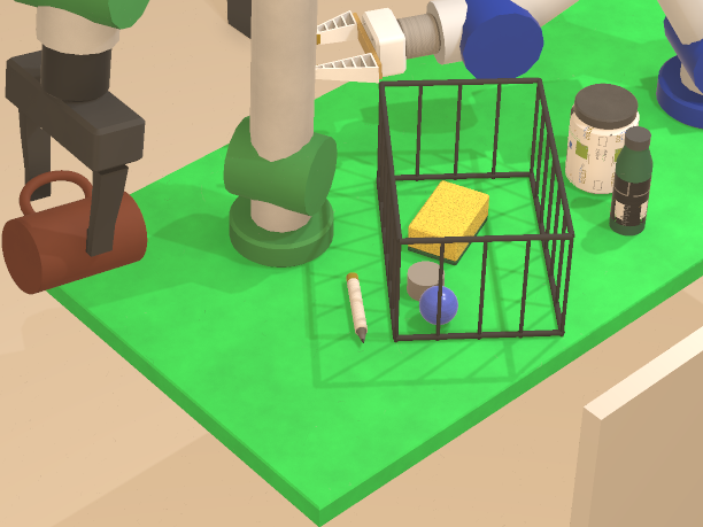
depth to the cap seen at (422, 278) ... 2.44 metres
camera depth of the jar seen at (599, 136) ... 2.53 metres
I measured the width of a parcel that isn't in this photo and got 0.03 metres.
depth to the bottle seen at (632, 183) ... 2.49 metres
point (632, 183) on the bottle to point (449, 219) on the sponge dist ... 0.22 metres
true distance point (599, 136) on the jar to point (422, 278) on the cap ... 0.29 metres
